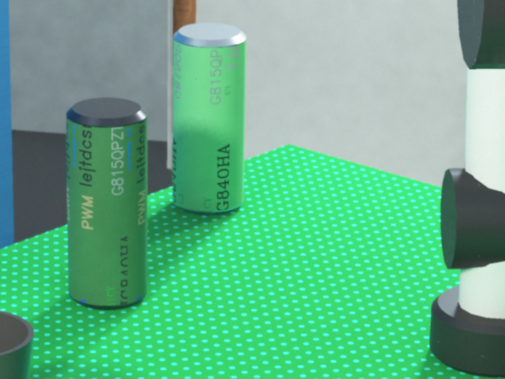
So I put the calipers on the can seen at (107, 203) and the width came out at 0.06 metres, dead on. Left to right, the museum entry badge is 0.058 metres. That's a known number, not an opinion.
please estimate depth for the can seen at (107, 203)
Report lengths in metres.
1.82
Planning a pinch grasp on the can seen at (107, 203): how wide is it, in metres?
0.06
